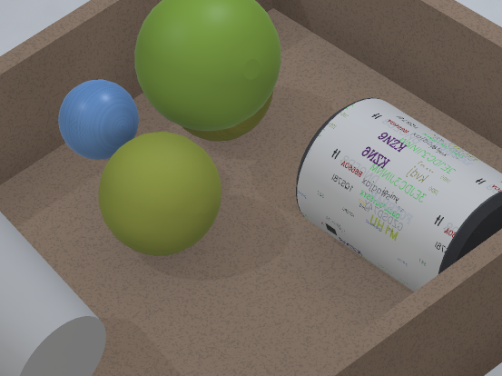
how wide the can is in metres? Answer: I'd say 0.07 m.
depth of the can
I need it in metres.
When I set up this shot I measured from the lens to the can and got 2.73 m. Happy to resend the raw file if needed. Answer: 2.73 m, as you mentioned.
